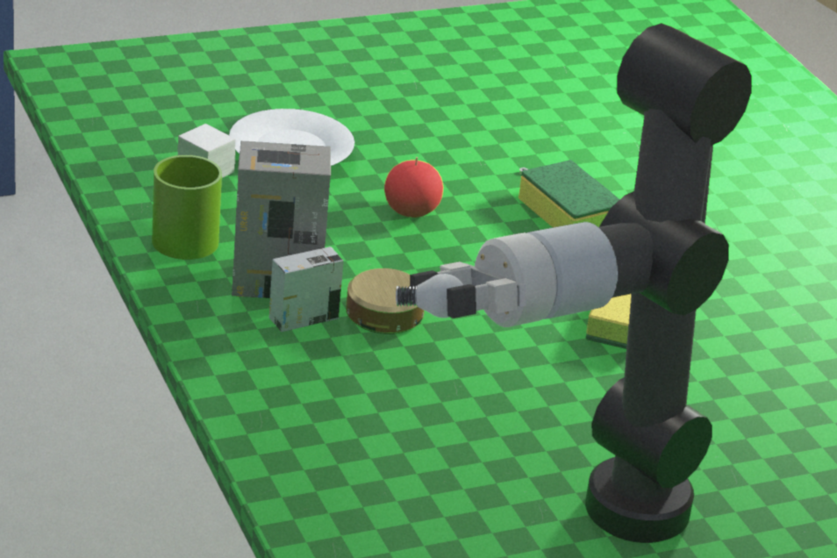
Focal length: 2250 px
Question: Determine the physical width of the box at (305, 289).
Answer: 0.08 meters

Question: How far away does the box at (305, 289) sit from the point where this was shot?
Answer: 2.39 meters

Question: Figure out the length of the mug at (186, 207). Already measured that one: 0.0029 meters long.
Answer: About 0.12 meters, going by the photo. Is 0.0029 meters a typo?

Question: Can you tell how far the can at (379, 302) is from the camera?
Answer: 2.4 meters

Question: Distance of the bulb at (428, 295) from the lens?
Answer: 1.79 meters

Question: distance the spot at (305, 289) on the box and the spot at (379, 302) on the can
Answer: 0.08 meters

